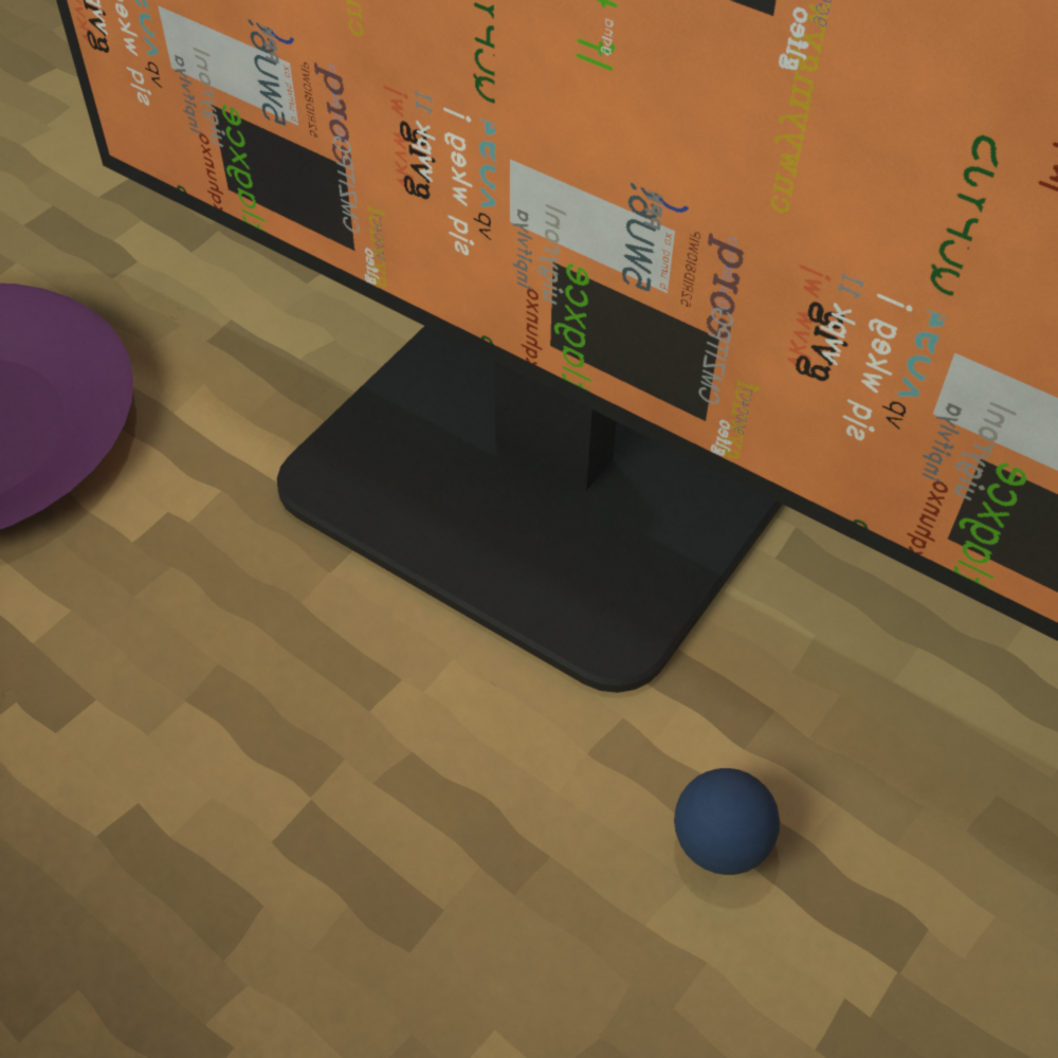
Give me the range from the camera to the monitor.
21.4 inches
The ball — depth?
21.3 inches
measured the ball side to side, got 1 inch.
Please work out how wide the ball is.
1 inch
